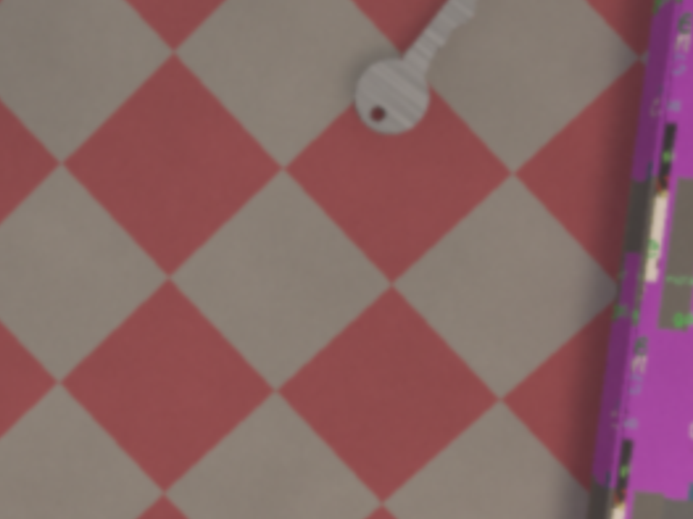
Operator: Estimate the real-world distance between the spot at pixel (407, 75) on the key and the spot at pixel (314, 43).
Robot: 2.5 centimetres
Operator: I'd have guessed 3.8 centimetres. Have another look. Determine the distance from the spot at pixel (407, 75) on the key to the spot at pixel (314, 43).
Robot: 2.5 centimetres
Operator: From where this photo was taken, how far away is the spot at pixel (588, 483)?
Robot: 22 centimetres
